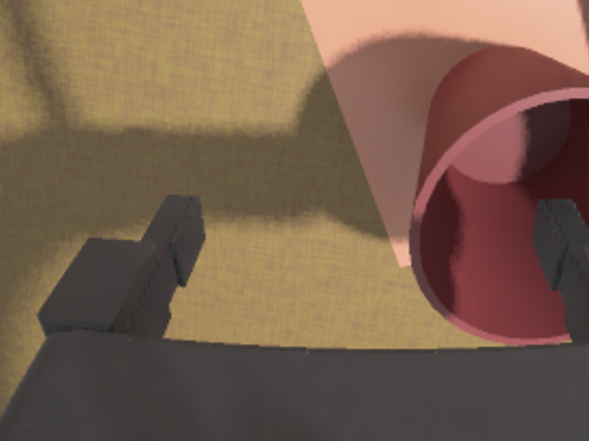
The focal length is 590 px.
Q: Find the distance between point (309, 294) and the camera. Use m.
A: 0.296 m
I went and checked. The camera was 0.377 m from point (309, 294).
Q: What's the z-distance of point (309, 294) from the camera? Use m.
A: 0.377 m
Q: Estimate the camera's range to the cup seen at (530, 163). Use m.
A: 0.306 m
